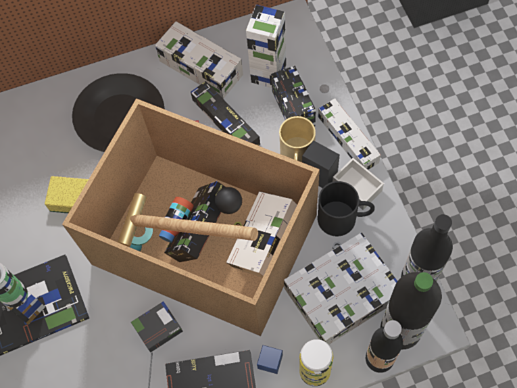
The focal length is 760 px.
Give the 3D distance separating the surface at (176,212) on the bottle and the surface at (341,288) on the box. 0.38 m.
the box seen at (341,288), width 0.2 m.
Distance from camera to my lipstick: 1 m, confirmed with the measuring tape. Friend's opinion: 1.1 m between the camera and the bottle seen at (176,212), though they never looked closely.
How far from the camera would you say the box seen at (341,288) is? 1.56 m.
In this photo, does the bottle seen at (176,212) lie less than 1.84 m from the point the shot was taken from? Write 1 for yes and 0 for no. 1
